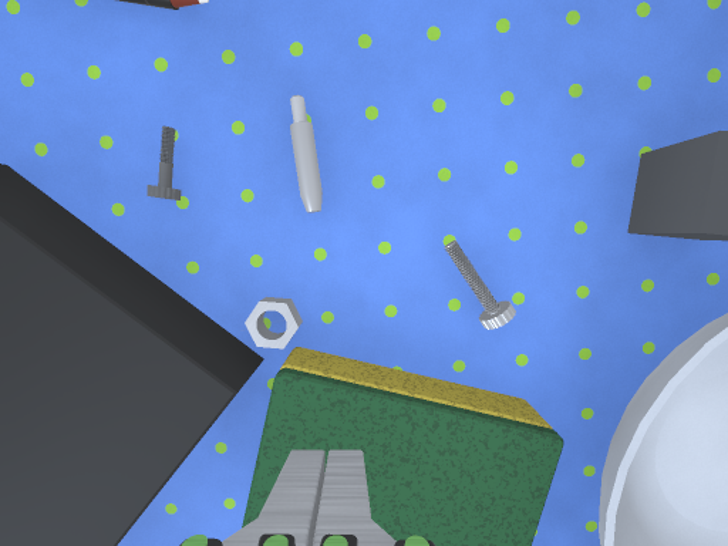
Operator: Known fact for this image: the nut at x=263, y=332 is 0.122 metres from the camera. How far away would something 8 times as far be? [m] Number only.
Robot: 0.976
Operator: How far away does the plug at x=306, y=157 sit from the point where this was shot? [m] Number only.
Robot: 0.113
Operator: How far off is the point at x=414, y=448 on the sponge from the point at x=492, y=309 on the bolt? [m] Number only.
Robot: 0.051
